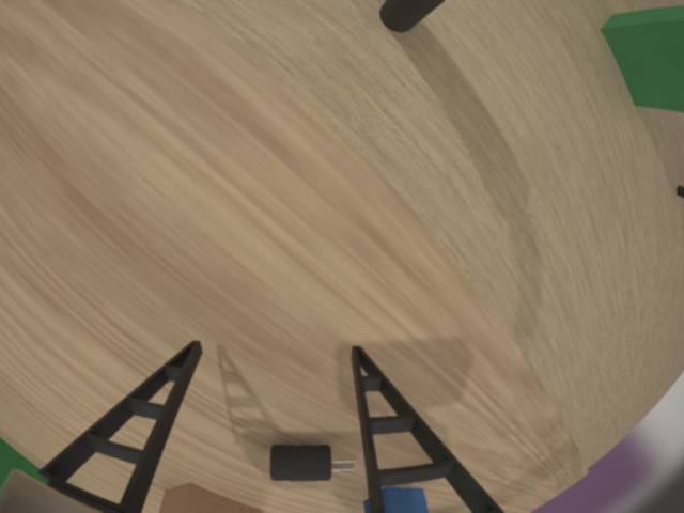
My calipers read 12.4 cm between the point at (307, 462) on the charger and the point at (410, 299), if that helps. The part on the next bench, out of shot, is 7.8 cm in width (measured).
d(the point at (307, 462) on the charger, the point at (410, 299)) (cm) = 12.4
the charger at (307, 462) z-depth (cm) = 16.3
